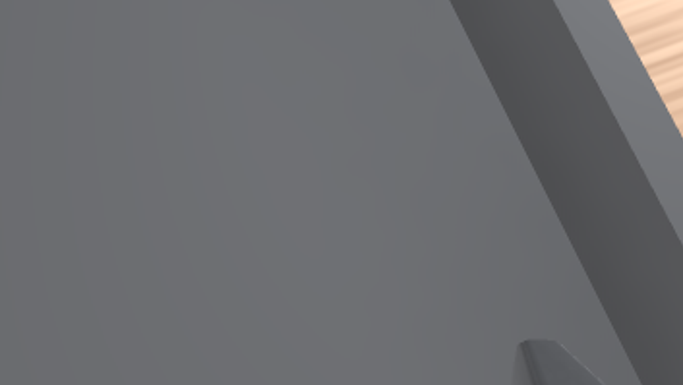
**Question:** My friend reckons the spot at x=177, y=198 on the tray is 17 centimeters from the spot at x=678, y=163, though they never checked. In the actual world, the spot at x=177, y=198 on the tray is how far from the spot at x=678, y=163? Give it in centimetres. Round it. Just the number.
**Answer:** 7

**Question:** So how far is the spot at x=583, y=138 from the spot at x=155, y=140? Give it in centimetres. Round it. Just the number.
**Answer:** 7

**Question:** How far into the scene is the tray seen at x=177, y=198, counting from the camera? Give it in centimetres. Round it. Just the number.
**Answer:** 16

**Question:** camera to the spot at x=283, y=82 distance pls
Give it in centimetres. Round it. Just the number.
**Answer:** 17

